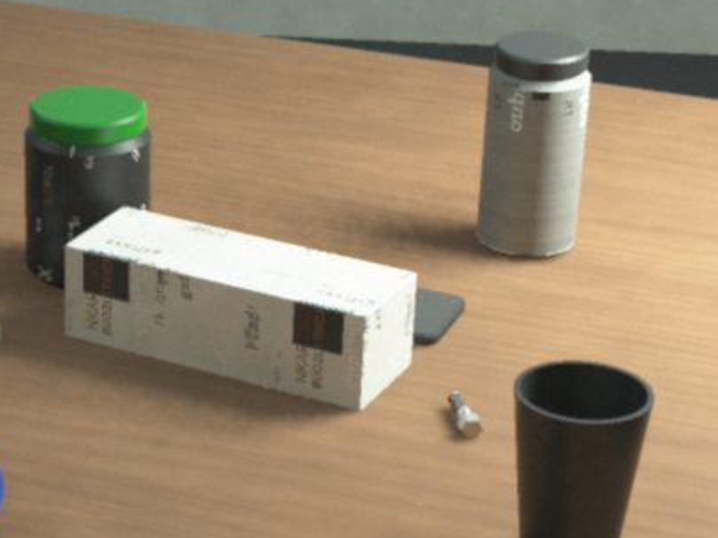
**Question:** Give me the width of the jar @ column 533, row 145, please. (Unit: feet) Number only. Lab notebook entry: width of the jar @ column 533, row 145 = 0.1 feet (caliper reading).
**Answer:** 0.1

